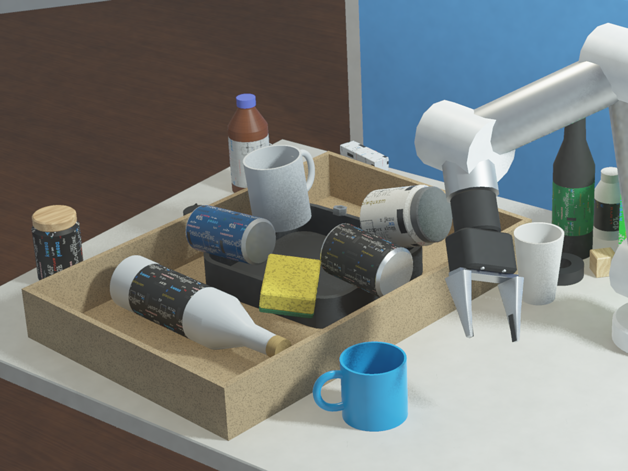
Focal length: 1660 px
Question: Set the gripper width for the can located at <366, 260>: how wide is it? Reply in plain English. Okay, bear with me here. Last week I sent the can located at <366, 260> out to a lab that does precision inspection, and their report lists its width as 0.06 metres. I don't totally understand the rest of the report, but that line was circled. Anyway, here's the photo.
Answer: I'll go with the given 0.06 metres.

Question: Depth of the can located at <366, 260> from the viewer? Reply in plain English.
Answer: The depth is 1.81 metres.

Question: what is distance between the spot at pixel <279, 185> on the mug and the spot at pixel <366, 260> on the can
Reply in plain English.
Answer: Straight line: 0.19 metres.

